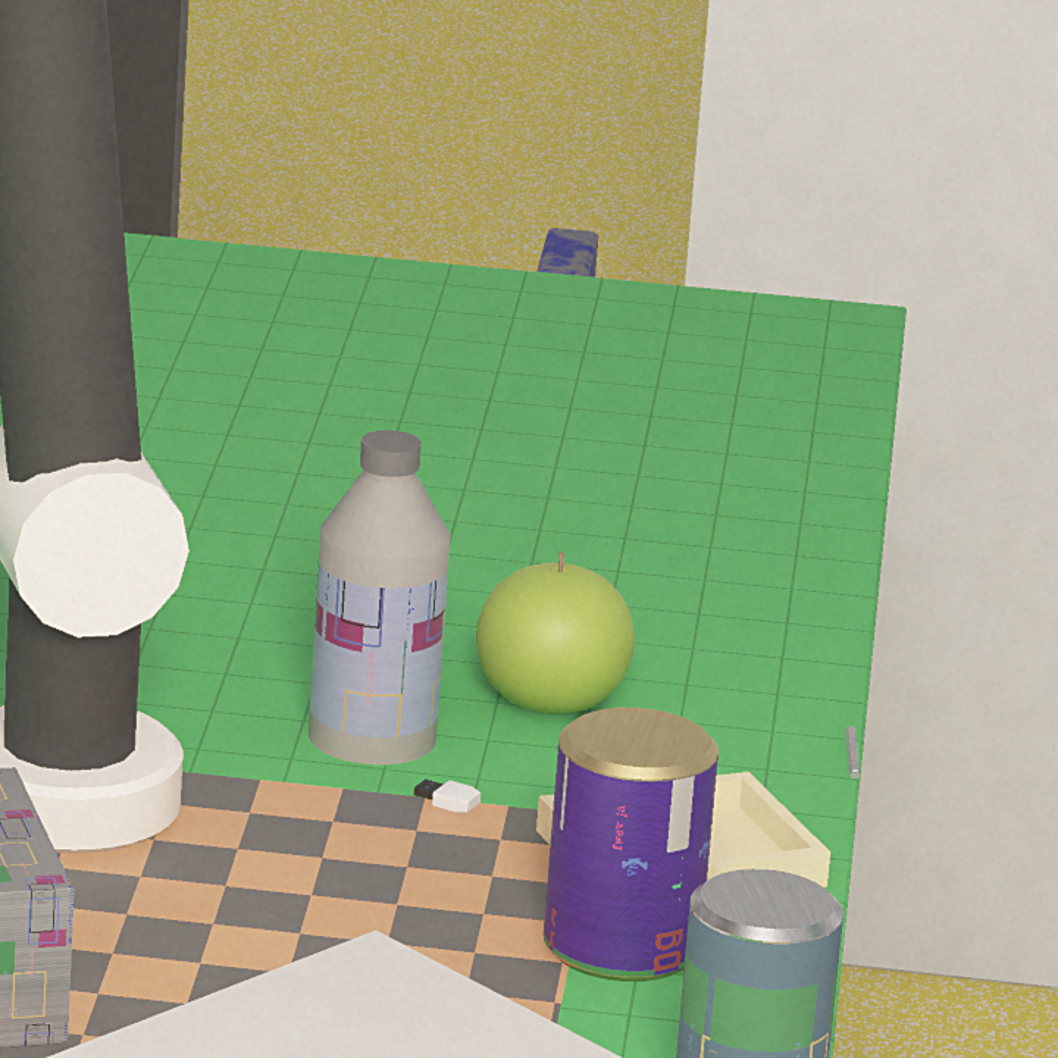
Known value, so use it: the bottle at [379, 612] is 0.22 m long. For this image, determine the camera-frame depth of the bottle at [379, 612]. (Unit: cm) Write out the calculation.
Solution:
Real size = 22.0 cm (your figure)
Opposite edges: (370, 763), (391, 431)
Size in the image = sqrt((391 - 370)**2 + (763 - 431)**2) = 333 px
Focal length ~ 5600 px
Distance = focal length * real size / size in the image = 5600 * 22.0 / 333 = 370.0 cm
